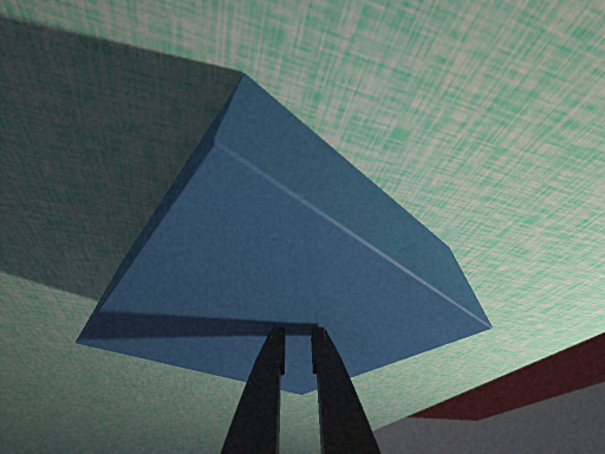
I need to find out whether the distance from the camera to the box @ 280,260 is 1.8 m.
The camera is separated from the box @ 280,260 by 0.093 m.
